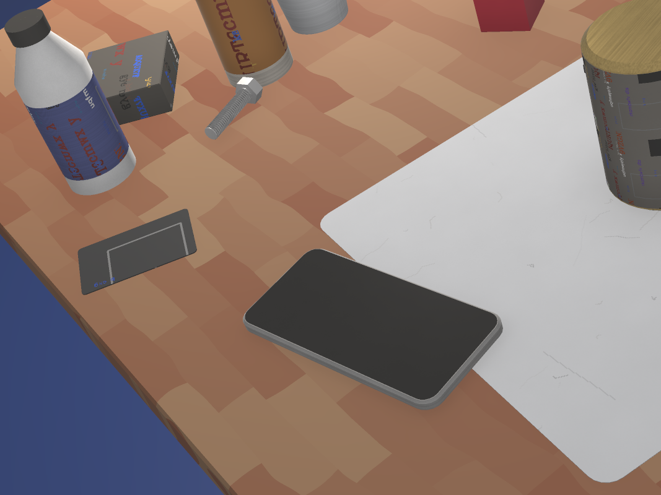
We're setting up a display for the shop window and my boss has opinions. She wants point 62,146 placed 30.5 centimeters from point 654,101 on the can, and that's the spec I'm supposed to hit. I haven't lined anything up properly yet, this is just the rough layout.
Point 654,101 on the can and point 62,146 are 44.4 centimeters apart.
